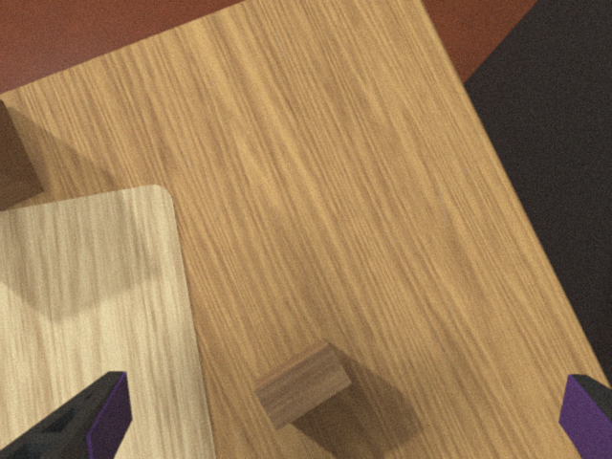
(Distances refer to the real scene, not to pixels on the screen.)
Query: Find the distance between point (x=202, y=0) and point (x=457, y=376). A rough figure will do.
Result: 112 centimeters.
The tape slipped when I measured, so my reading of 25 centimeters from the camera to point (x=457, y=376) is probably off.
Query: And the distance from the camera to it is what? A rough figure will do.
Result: 27 centimeters.
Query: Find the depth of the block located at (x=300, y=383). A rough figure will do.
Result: 23 centimeters.
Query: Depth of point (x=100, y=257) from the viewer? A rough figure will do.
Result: 26 centimeters.
